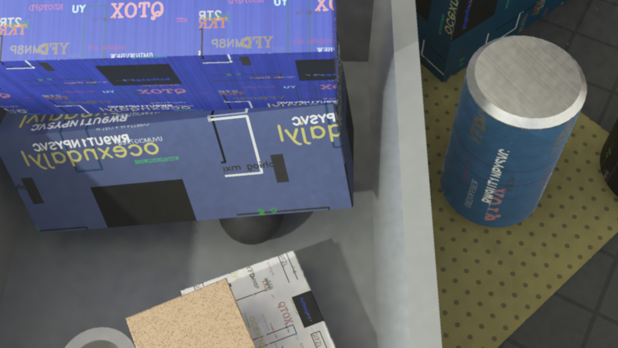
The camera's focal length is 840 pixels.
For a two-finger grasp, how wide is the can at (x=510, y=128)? about 0.064 m
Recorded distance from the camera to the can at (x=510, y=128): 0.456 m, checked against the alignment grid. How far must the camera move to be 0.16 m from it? 0.296 m
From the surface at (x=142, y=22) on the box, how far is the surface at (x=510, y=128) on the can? about 0.21 m
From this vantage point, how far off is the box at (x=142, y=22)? about 0.375 m
